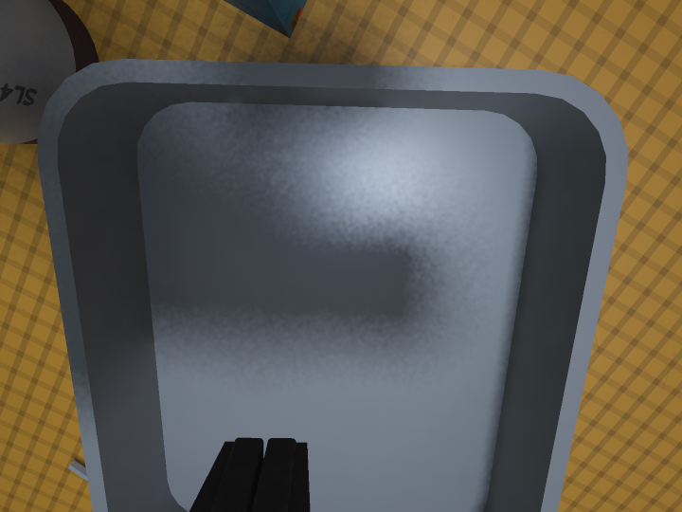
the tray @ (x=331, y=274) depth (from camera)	175 mm
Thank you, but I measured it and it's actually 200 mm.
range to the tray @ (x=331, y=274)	200 mm
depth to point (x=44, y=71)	152 mm
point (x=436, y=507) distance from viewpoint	234 mm
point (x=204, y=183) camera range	191 mm
